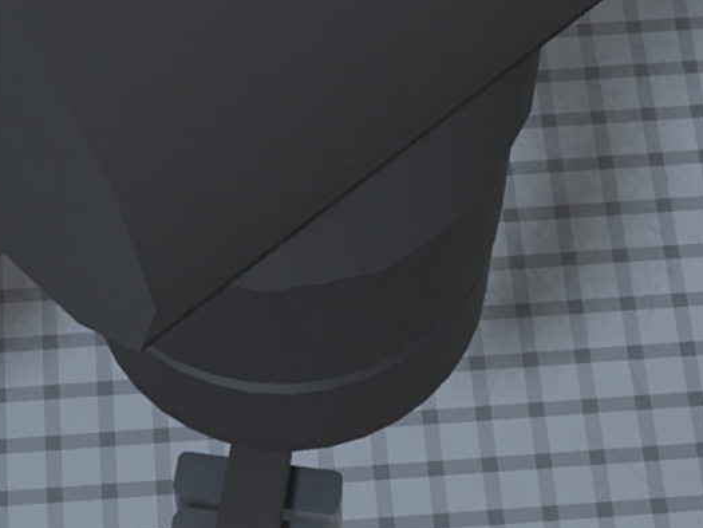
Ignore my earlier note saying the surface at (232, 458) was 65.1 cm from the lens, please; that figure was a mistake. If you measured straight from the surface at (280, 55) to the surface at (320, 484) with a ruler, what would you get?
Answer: 16.6 cm
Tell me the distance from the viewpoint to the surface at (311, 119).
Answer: 18.7 cm
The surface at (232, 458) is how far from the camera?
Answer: 33 cm
